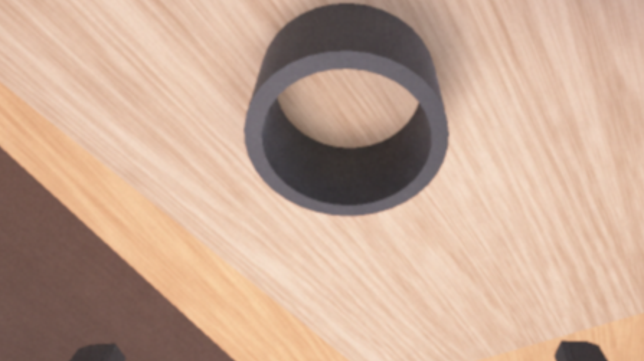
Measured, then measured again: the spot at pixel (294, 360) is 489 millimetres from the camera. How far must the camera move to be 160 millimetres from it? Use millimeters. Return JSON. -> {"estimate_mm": 329}
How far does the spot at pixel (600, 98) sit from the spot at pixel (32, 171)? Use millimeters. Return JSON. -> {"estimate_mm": 359}
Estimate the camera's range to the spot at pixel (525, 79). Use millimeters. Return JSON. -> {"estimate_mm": 268}
